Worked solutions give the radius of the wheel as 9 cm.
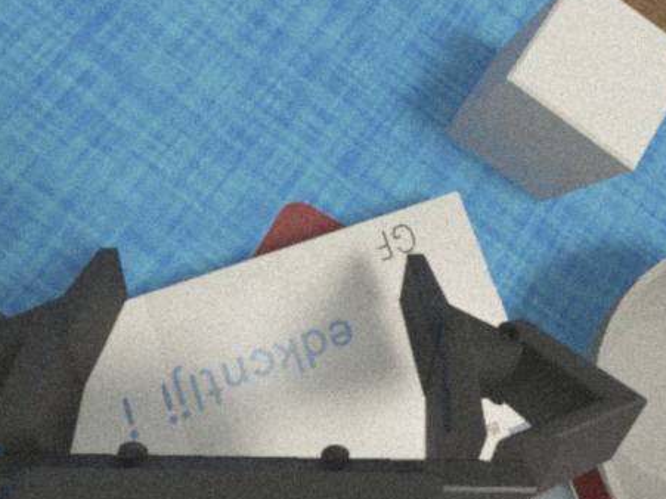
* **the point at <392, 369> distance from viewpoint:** 16 cm.
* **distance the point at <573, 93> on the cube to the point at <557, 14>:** 3 cm.
